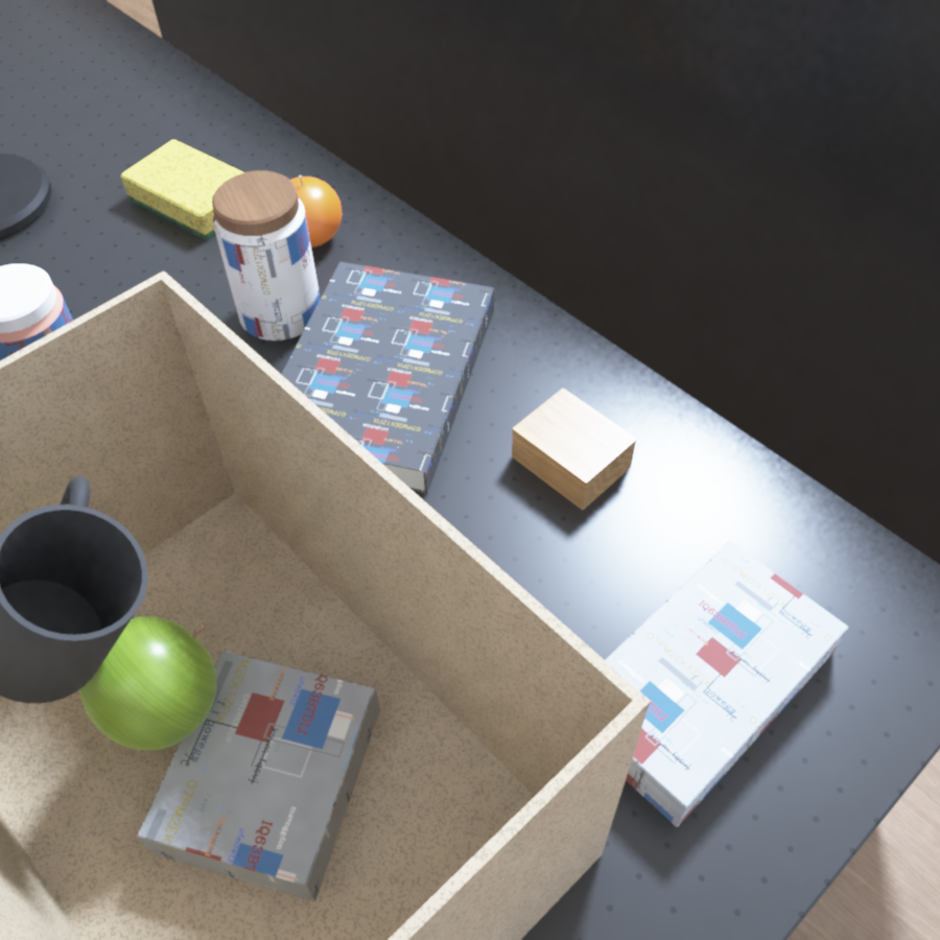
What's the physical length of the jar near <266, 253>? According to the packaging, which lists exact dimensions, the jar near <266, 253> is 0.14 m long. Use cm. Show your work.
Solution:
Real size ~ 14.0 cm, as given
There's nothing to calculate: the length is 14.0 cm.
